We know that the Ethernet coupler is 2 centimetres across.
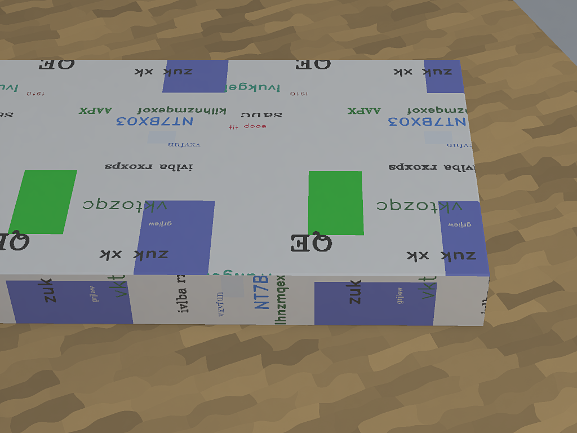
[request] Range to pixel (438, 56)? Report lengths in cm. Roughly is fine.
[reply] 69
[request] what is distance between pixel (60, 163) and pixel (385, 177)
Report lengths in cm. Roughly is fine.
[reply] 15
